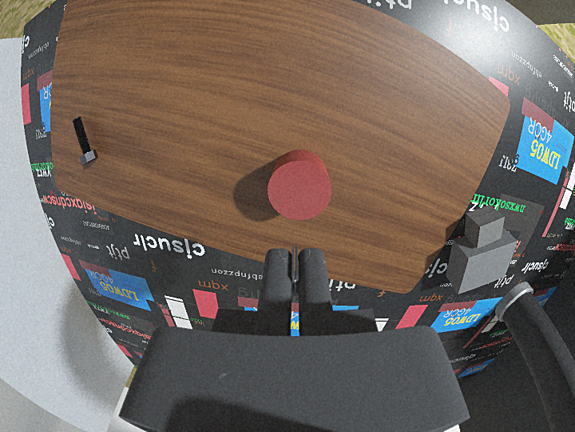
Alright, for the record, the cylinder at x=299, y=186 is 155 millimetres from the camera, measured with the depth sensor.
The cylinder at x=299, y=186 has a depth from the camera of 155 millimetres.
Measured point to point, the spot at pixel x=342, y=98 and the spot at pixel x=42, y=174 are 379 millimetres apart.
